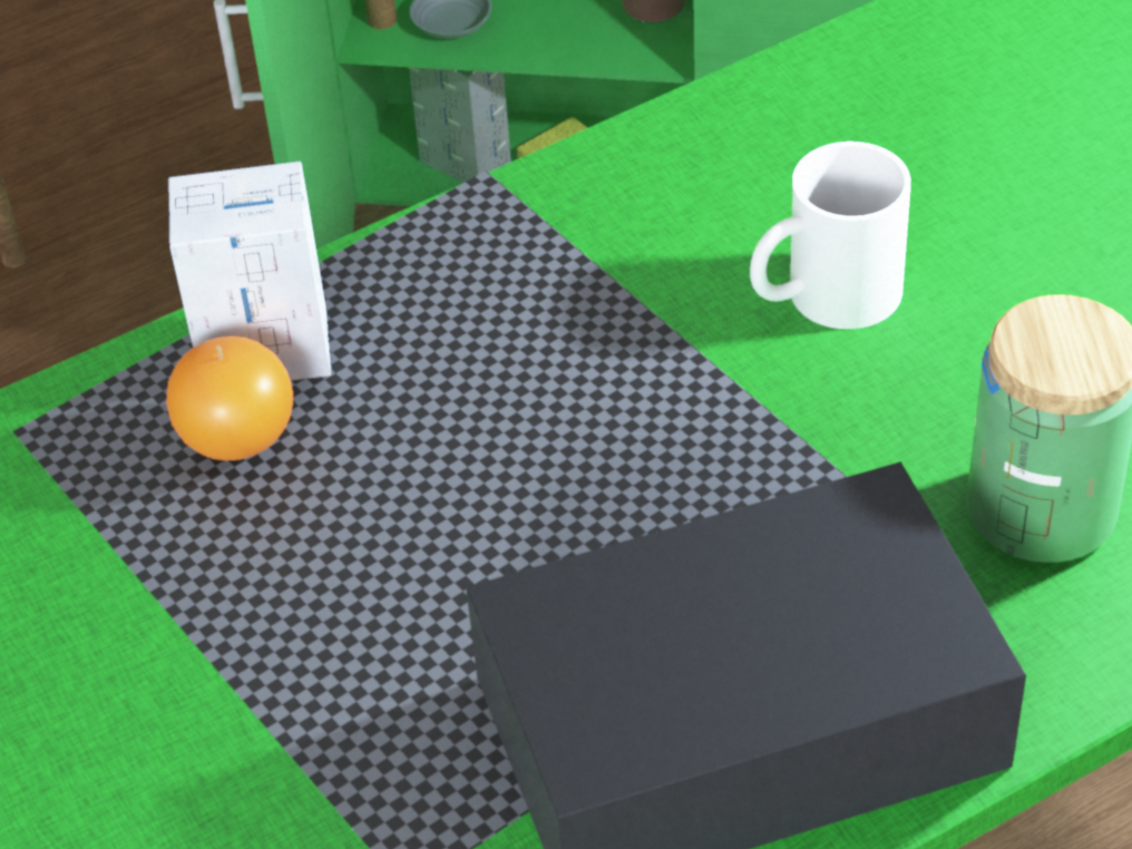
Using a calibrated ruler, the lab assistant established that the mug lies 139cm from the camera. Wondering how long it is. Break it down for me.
Distance from the camera ≈ 139.0 cm (given)
Opposite edges: (808, 317), (885, 150)
Size in pixels = √((885 - 808)² + (317 - 150)²) = 184 px
Focal length ≈ 2450 px
Actual size = distance from the camera · size in pixels / focal length = 139.0 · 184 / 2450 = 10.4 cm
